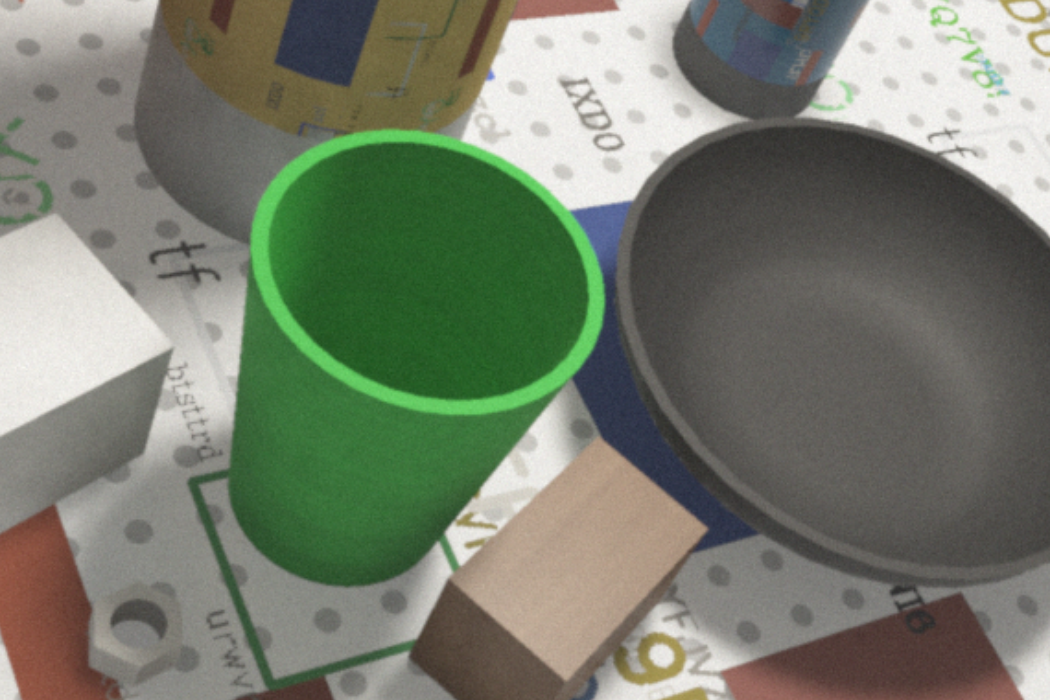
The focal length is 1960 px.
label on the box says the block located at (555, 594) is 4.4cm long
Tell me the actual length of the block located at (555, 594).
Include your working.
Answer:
True size = 4.4 cm, as given
No estimate is needed, so the answer is 4.4 cm.
